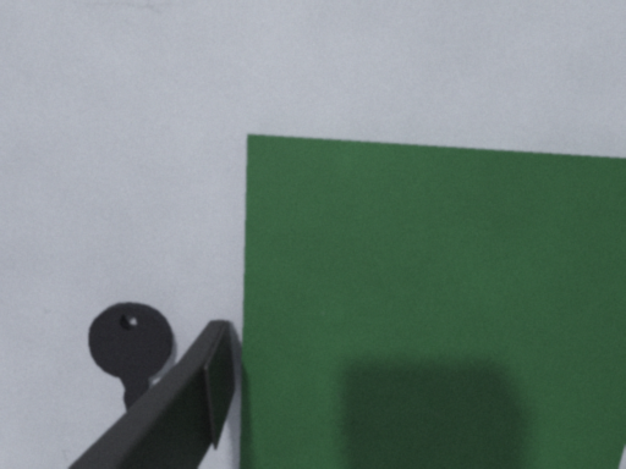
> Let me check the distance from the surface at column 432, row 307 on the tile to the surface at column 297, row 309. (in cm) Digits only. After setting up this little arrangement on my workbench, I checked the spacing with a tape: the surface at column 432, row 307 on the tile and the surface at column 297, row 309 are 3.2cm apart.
3.2
